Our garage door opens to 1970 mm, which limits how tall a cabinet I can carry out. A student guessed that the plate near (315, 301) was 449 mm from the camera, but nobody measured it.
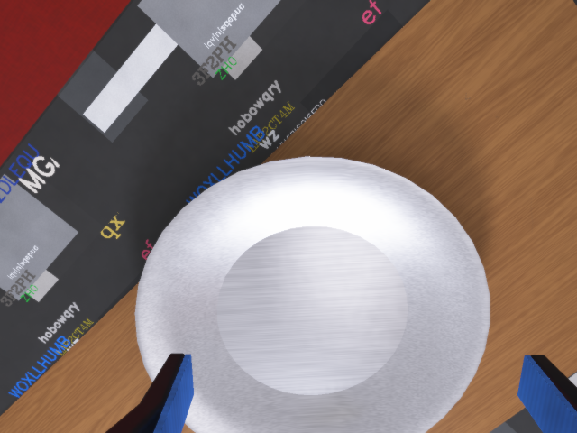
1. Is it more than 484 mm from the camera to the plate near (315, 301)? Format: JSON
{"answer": false}
